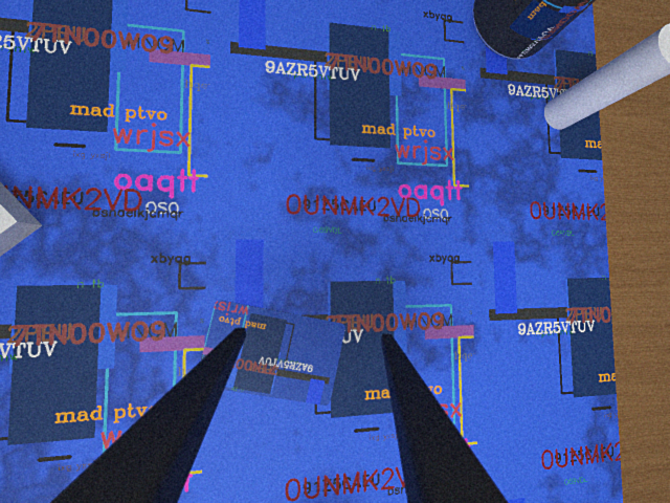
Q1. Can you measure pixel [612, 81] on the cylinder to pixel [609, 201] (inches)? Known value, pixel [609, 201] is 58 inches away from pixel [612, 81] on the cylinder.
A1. 58 inches

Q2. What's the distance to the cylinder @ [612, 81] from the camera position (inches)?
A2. roughly 6.6 inches

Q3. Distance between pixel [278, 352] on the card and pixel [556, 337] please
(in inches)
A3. roughly 8 inches

